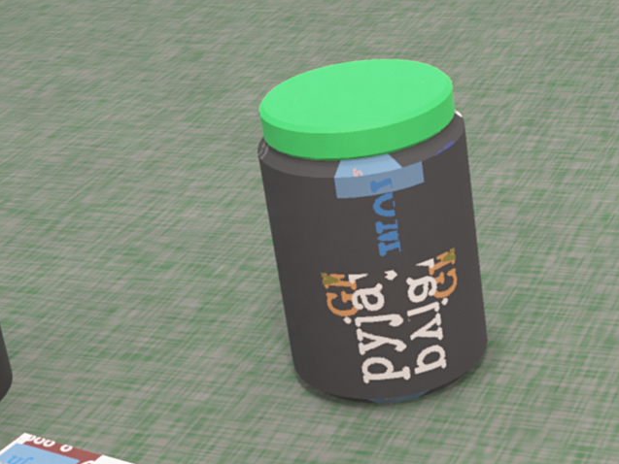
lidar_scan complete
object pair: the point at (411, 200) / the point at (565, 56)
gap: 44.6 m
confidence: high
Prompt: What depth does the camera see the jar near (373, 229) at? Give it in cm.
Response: Approximately 62.4 centimetres

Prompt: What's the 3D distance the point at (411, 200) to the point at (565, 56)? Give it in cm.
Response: About 44.6 centimetres, going by the photo. Is 44.6 m a typo?

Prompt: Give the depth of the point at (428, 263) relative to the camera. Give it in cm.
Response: Approximately 63.7 centimetres

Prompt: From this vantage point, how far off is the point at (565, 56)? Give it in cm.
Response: Approximately 103.5 centimetres

